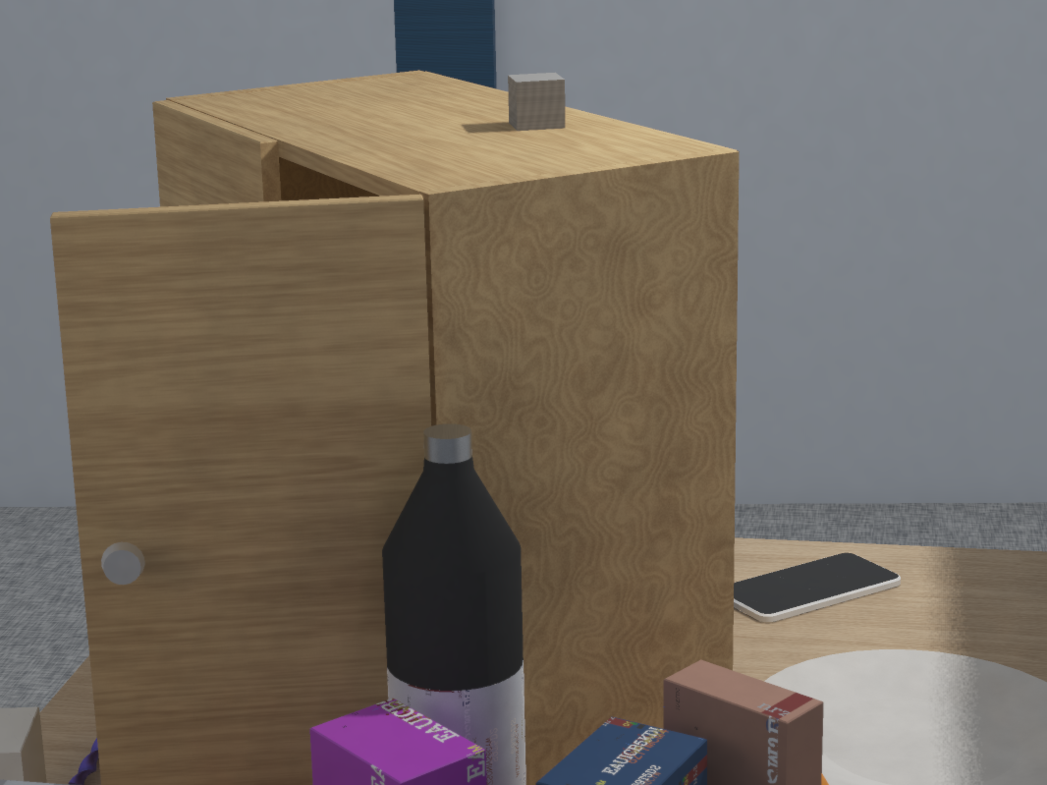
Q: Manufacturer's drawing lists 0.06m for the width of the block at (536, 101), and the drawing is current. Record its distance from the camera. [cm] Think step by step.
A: True span ≈ 6.0 cm (given)
Opposite edges: (509, 102), (564, 100)
Apparent span = √((564 − 509)² + (102 − 100)²) = 55 px
Focal length ≈ 2030 px
Distance = focal length × true span / apparent span = 2030 × 6.0 / 55 = 221.5 cm
